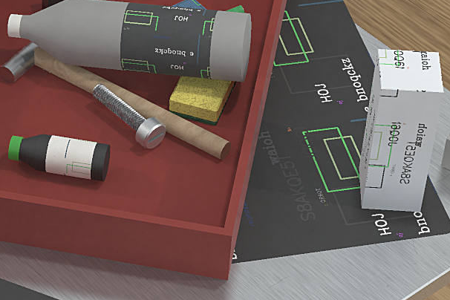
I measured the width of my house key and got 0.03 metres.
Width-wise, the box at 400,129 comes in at 0.08 metres.
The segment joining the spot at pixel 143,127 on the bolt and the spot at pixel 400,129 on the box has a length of 0.32 metres.
